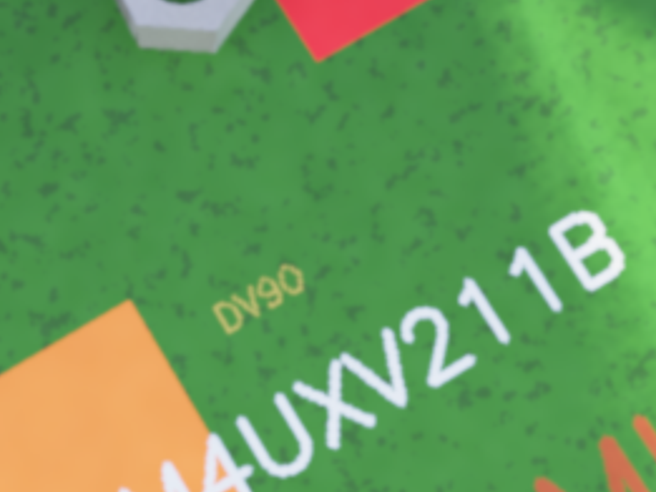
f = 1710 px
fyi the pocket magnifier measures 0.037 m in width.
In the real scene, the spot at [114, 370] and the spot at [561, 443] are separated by 0.062 m, point to point.
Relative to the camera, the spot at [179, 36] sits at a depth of 0.24 m.
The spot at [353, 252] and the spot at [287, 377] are 0.02 m apart.
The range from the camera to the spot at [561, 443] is 0.239 m.
